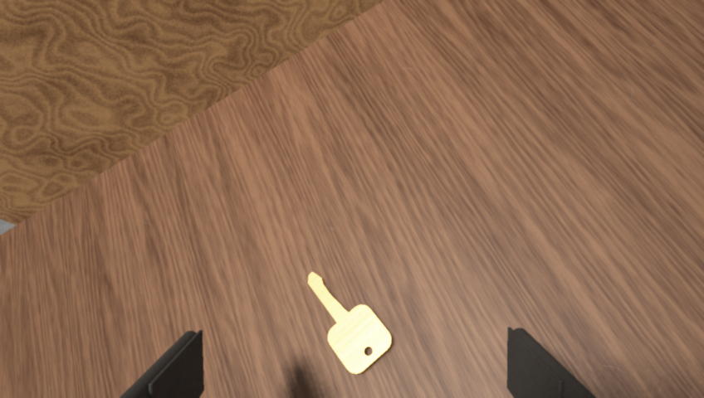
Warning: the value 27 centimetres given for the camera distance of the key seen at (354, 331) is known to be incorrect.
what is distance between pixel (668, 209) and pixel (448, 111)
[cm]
Roughly 11 centimetres in a straight line.
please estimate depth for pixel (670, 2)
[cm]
24 centimetres.
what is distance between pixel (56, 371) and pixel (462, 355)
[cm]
About 21 centimetres apart.
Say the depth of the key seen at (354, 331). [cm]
Roughly 22 centimetres.
